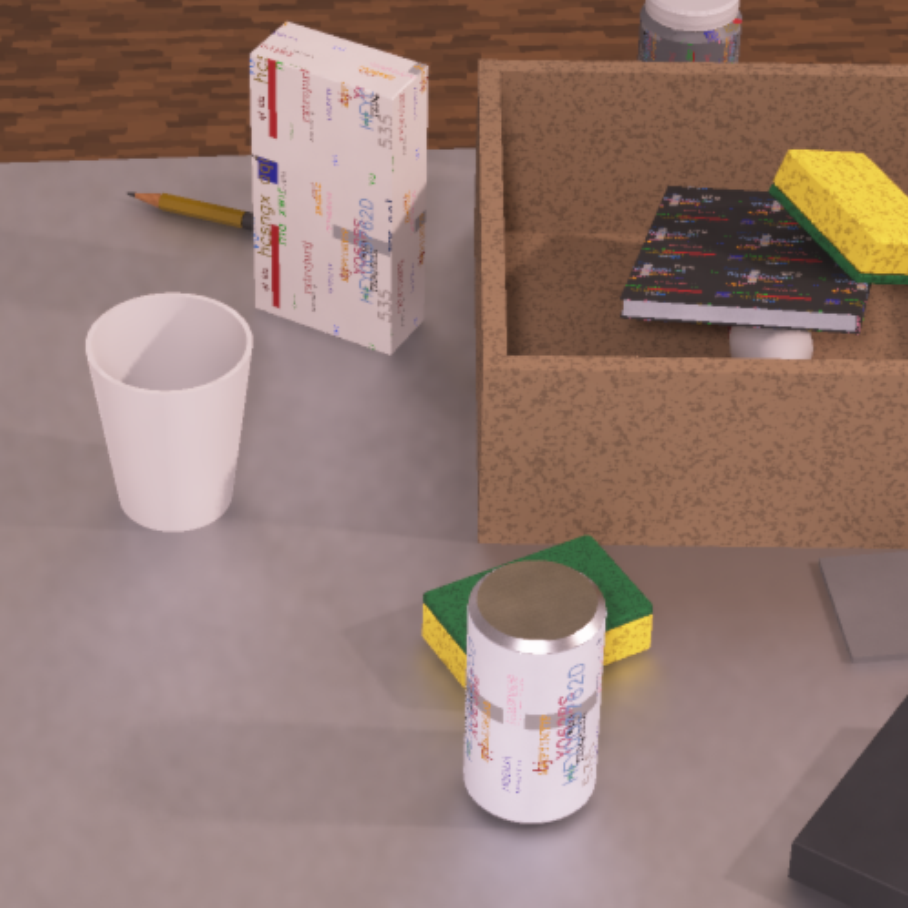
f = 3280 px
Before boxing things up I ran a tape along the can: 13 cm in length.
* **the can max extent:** 13 cm.
